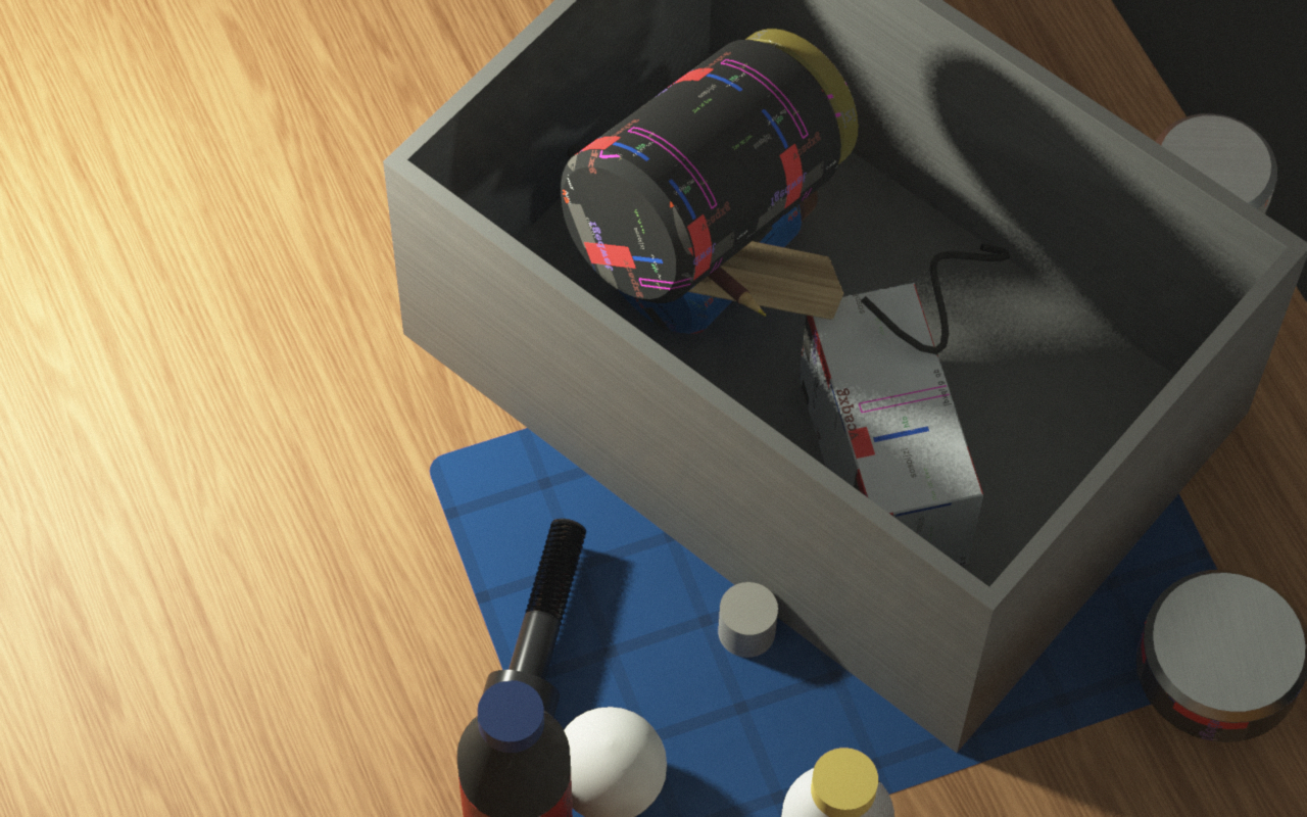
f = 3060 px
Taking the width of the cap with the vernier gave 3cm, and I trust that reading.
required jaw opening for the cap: 3cm
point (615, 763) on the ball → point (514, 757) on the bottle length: 12cm
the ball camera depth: 156cm
